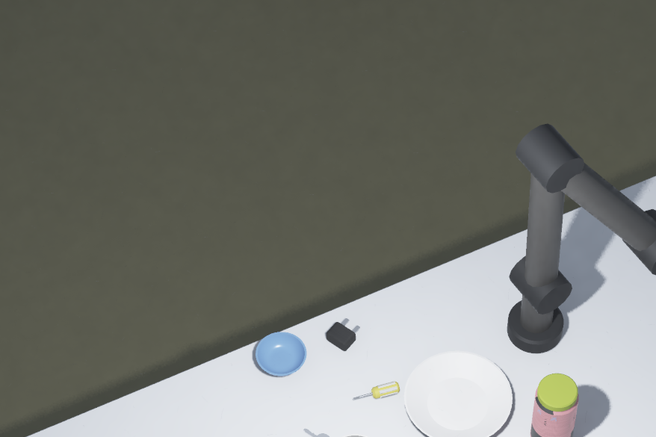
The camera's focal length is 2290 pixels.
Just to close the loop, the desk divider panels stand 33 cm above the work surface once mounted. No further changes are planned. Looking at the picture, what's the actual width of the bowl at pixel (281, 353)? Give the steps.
Depth: about 359.3 cm
Edge pixels: (255, 354), (305, 354)
Size in the image = 305 - 255 = 50 px
Real size = depth * size in the image / focal length = 359.3 * 50 / 2290 = 7.8 cm
